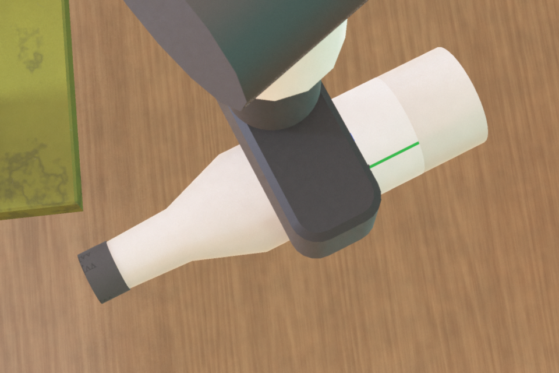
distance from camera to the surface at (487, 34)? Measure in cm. 180.1
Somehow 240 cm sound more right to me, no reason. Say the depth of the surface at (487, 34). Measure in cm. 180.1
